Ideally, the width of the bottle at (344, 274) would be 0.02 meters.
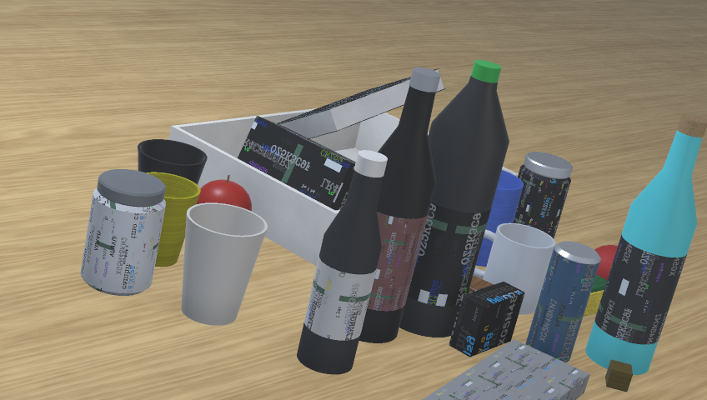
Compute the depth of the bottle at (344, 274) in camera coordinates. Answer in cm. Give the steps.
True span ≈ 5.9 cm
Opposite edges: (319, 255), (376, 269)
Apparent span = √((376 - 319)² + (269 - 255)²) = 59 px
Focal length ≈ 1310 px
Distance = focal length × true span / apparent span = 1310 × 5.9 / 59 = 131.0 cm
